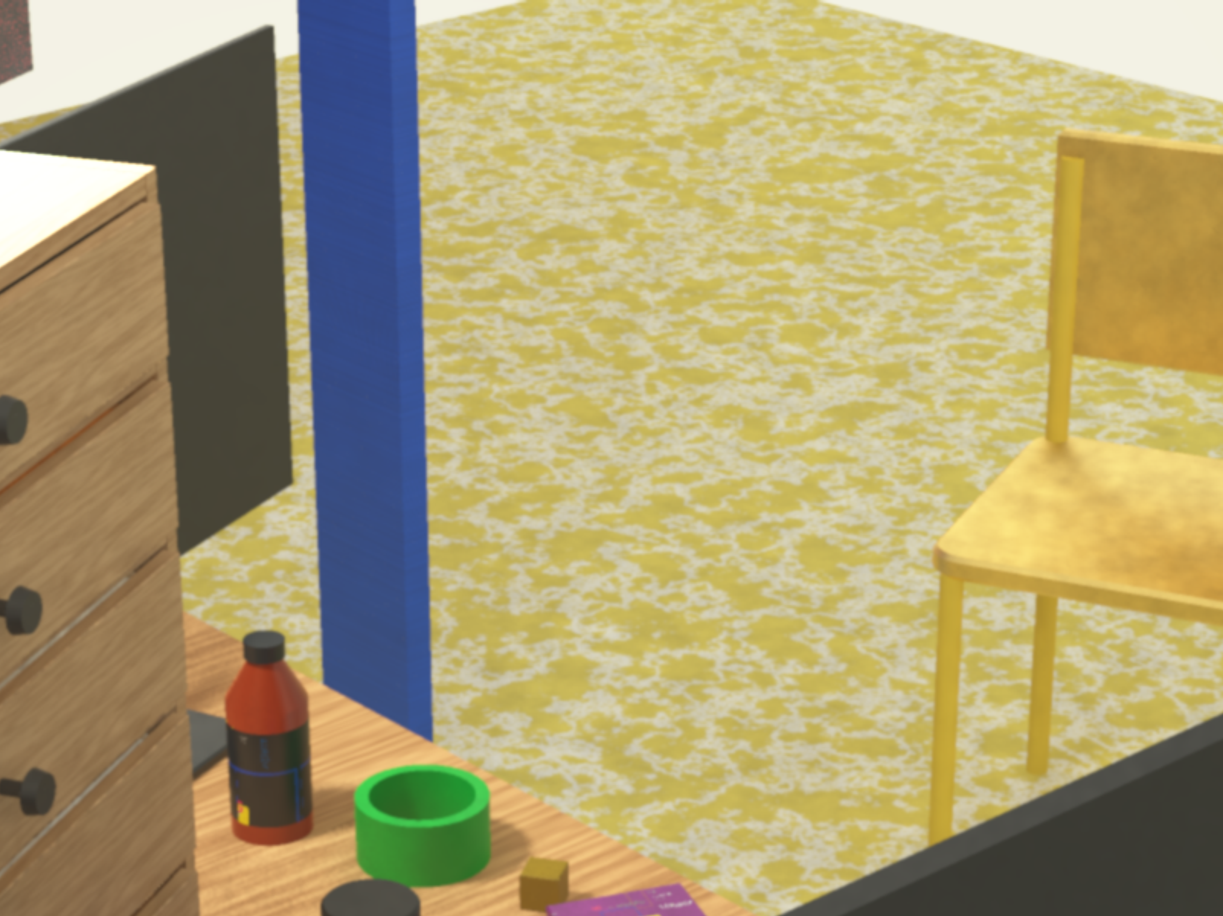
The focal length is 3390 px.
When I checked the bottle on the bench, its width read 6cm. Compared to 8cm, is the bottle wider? No
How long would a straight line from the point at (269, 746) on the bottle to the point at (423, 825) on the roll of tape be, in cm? Straight line: 14cm.
